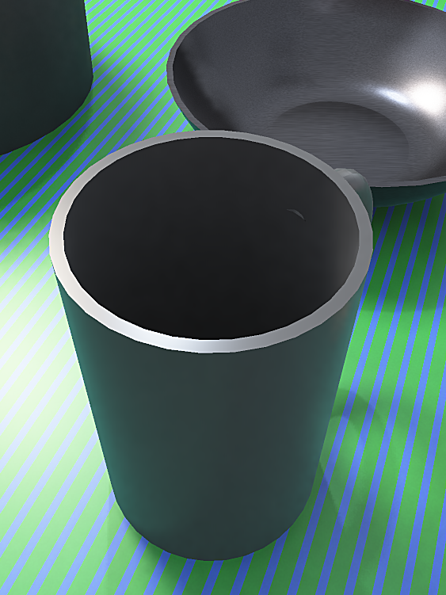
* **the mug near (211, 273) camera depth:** 0.203 m.
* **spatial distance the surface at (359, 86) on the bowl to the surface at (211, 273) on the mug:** 0.219 m.
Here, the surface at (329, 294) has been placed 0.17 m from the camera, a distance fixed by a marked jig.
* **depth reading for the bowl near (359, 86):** 0.363 m.
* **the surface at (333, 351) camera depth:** 0.136 m.
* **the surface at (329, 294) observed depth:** 0.17 m.
